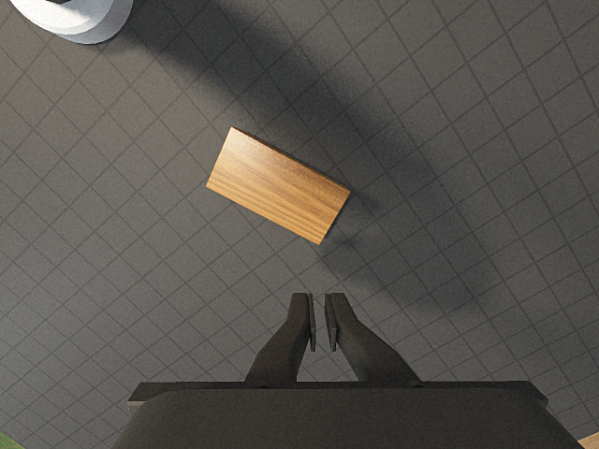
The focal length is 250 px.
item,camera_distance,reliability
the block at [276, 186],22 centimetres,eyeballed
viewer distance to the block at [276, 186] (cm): 19.9
